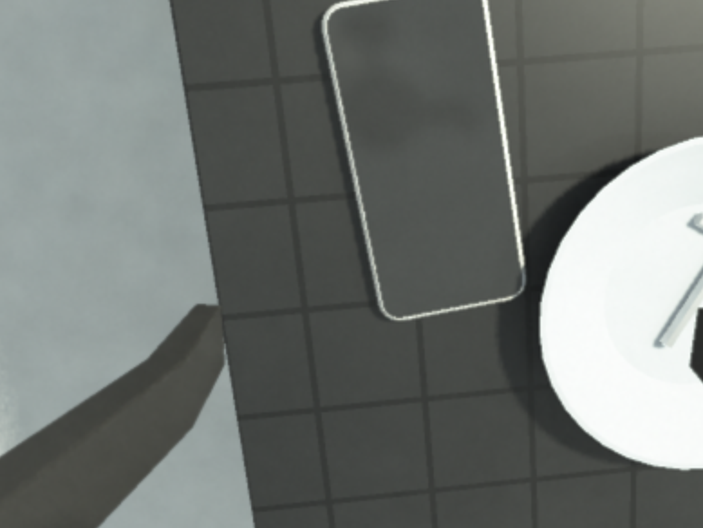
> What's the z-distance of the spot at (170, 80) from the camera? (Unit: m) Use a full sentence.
The distance from the camera to the spot at (170, 80) is 0.906 m.
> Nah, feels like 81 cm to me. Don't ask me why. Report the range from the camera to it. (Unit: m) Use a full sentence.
Relative to the camera, the spot at (170, 80) sits at a depth of 0.906 m.
